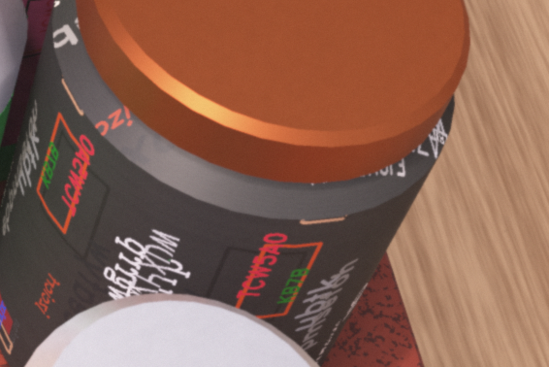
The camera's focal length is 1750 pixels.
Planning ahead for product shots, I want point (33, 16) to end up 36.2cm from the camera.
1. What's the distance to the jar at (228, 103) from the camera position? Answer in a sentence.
The camera sees the jar at (228, 103) at a depth of 31.5cm.
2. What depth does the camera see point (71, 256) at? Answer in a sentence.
The distance between the lens and point (71, 256) is 35.7cm.
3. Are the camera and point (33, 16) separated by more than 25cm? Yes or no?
Yes.
